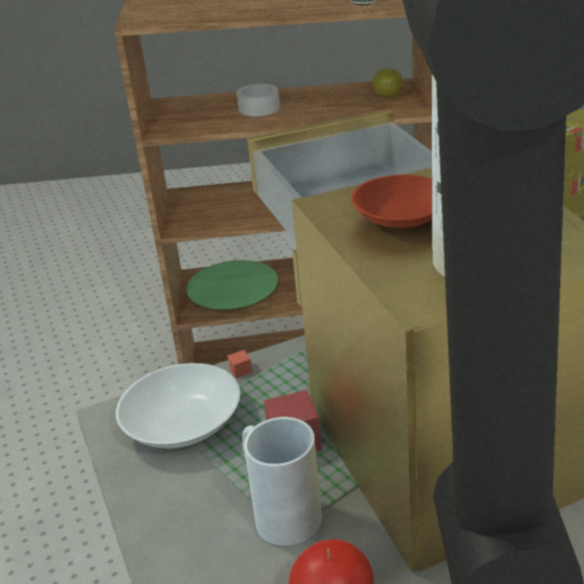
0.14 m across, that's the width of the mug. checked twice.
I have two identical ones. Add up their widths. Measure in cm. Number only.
28

